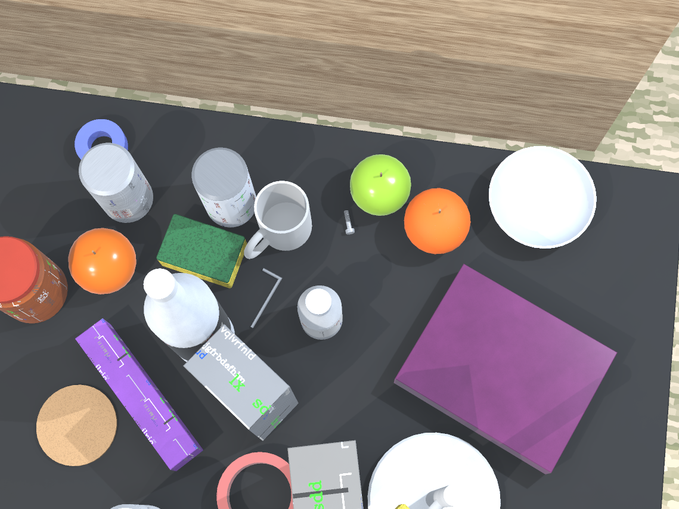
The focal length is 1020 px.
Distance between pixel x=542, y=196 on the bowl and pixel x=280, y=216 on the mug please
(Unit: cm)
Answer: 33.6 cm
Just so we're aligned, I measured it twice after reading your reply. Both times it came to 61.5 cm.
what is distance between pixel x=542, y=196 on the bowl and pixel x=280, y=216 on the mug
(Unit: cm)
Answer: 61.5 cm
